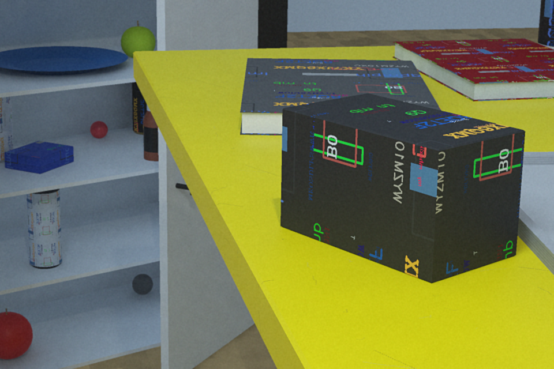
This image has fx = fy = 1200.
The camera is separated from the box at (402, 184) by 0.628m.
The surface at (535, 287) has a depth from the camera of 0.622m.
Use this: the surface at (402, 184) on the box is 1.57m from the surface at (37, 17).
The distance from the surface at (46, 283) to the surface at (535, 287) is 1.388m.
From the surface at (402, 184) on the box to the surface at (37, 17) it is 1.57m.
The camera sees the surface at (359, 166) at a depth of 0.65m.
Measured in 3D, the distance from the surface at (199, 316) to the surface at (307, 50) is 0.788m.
